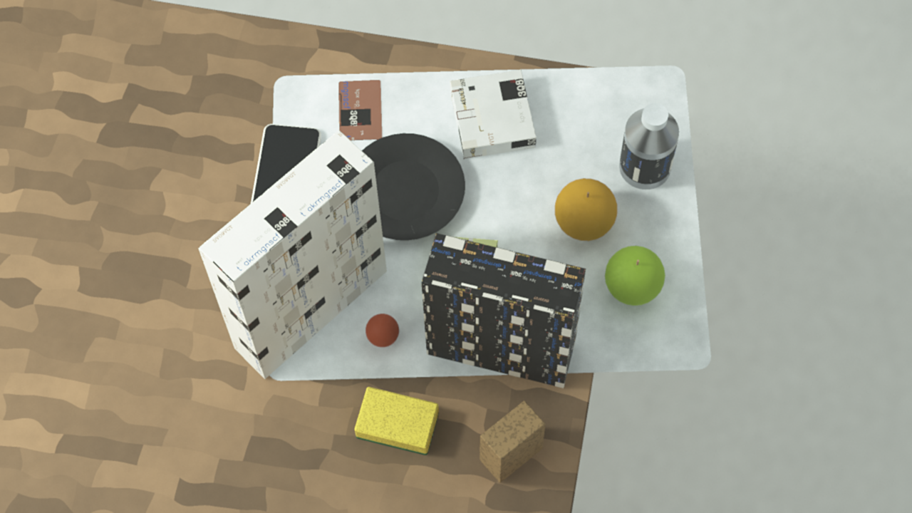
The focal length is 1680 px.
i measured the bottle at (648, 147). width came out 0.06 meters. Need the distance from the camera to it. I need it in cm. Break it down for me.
True size ≈ 6.0 cm (your figure)
Edges: (623, 141), (675, 151)
Apparent size = √((675 − 623)² + (151 − 141)²) = 53 px
Distance = focal length × true size / apparent size = 1680 × 6.0 / 53 = 190.2 cm
